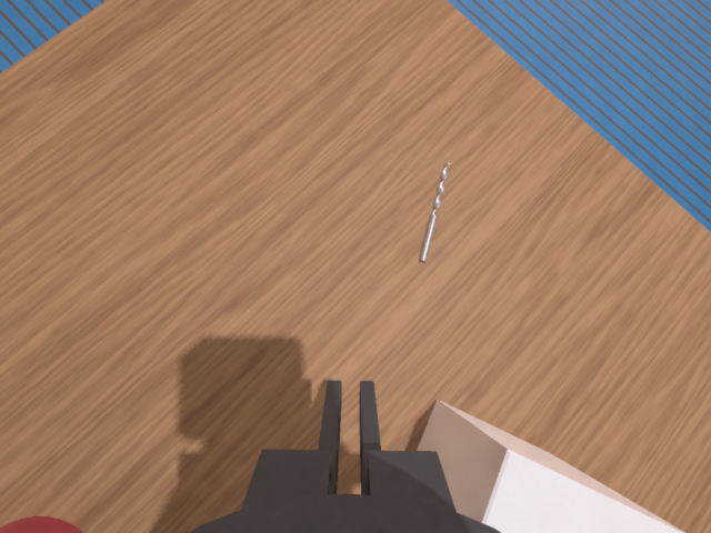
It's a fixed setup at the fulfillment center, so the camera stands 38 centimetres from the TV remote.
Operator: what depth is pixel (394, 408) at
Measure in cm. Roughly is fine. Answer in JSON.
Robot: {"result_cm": 18}
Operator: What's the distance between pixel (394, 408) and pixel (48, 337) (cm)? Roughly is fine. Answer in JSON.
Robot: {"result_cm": 18}
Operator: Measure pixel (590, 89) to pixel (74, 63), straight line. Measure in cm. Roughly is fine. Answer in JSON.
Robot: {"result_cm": 142}
